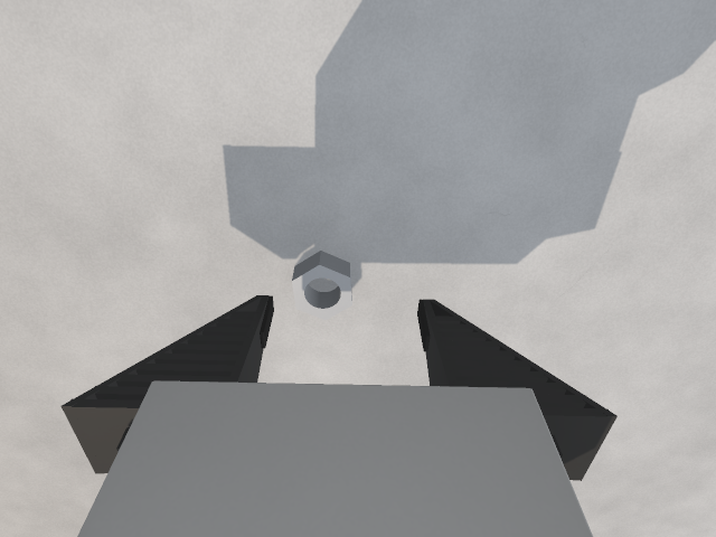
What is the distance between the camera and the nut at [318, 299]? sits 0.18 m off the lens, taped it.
0.18 m
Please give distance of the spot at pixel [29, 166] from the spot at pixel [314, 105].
about 0.101 m
